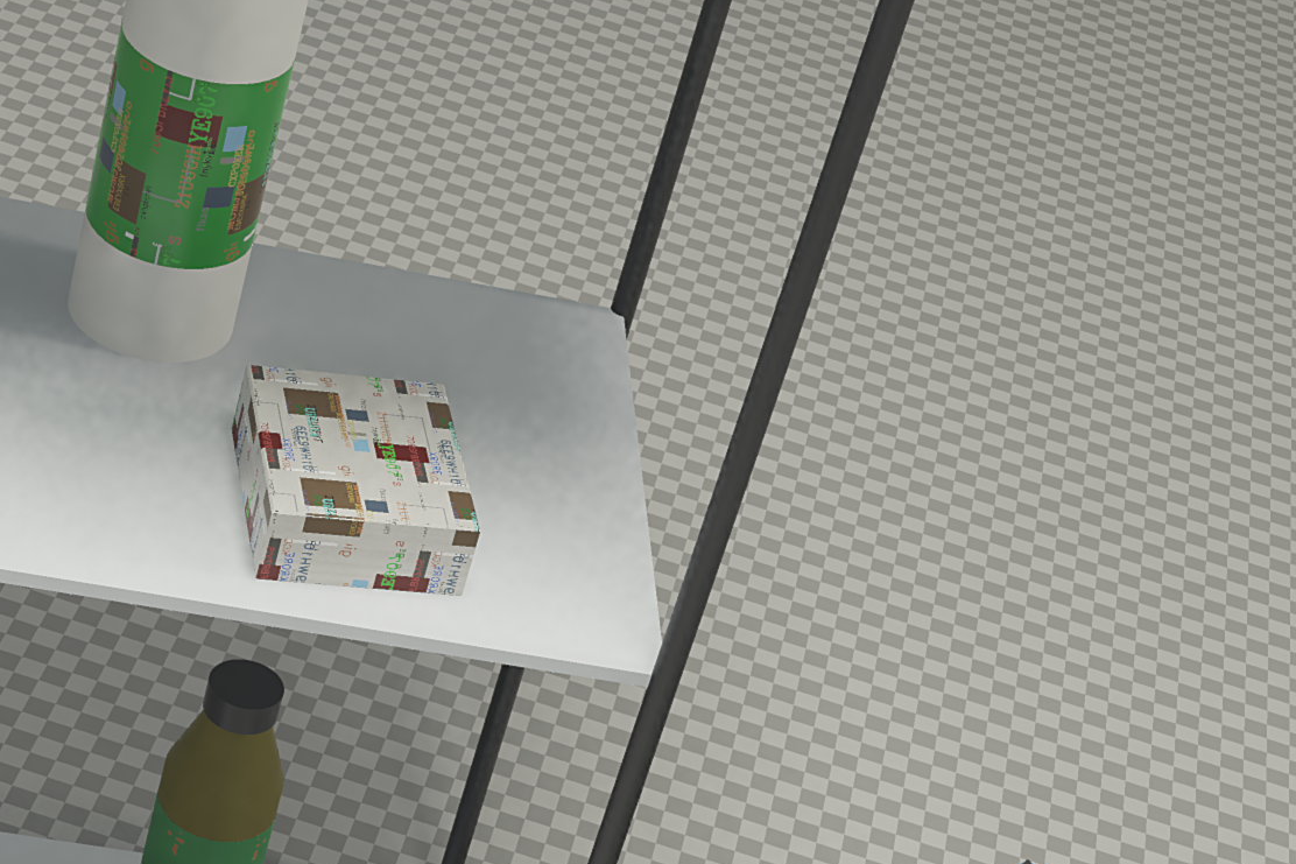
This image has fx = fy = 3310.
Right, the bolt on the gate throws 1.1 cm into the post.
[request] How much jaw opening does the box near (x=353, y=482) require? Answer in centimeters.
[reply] 7.9
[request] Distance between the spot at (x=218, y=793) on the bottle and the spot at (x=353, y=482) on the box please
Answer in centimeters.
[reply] 25
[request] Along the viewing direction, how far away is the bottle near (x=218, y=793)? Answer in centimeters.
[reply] 129.8
